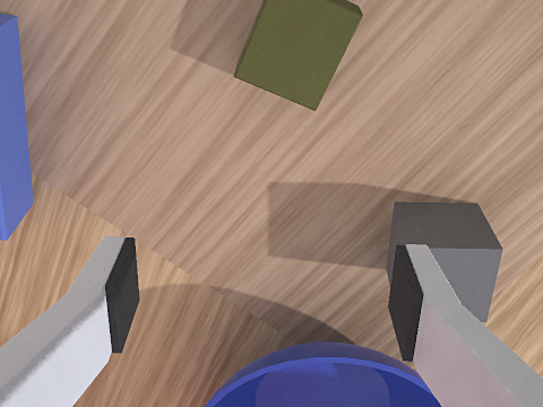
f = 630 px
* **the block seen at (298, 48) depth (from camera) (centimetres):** 21.6
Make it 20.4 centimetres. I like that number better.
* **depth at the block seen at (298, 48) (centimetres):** 21.6
